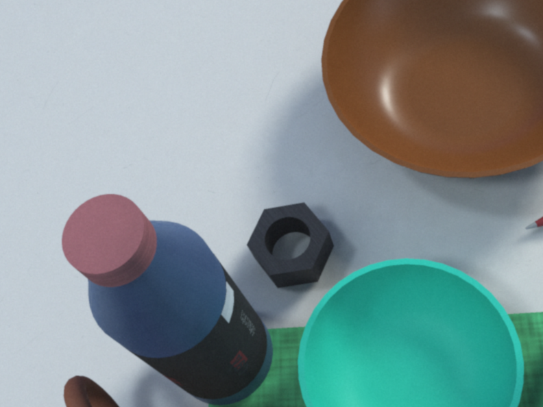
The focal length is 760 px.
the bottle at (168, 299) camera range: 11 inches
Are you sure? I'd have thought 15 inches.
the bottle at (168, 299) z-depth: 11 inches
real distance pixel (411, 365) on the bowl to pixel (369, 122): 5.3 inches
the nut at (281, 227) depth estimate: 16.3 inches
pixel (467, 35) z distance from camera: 17.8 inches
